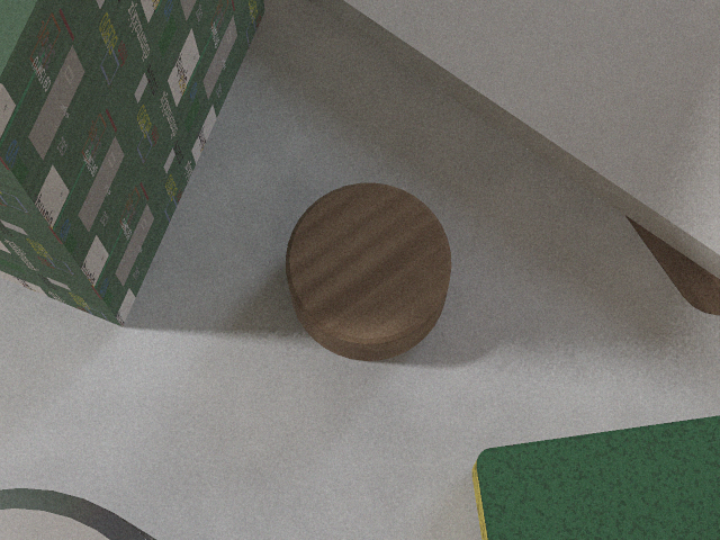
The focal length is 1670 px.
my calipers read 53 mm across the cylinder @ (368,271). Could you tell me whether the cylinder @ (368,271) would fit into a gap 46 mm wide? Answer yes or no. no
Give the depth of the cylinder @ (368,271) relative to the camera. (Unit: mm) 539
